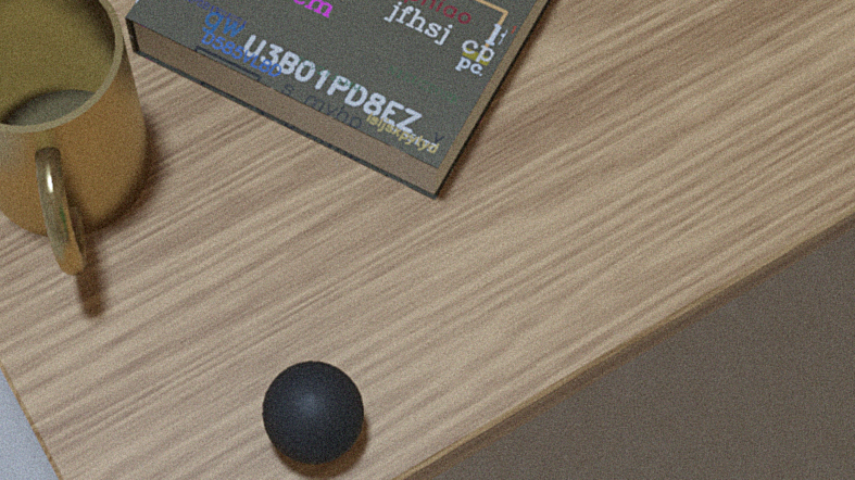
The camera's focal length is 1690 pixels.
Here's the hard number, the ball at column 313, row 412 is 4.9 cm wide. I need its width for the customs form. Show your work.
Actual size ≈ 4.9 cm (from the question)
There's nothing to calculate: the width is 4.9 cm.
